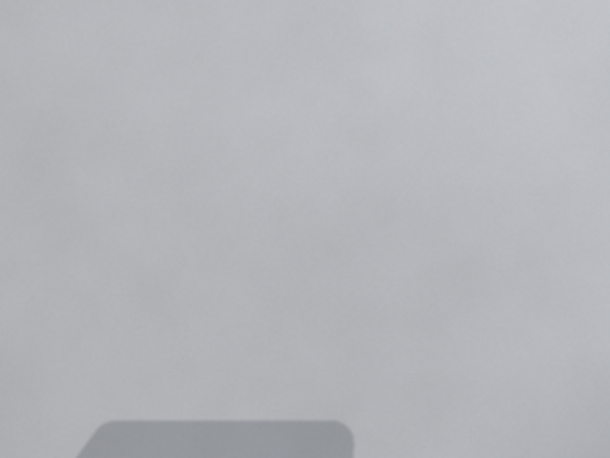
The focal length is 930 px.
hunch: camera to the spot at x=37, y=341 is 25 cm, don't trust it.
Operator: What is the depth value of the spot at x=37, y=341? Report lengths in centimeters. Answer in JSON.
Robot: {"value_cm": 27.4}
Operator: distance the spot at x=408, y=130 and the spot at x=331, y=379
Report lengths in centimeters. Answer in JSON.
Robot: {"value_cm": 7.2}
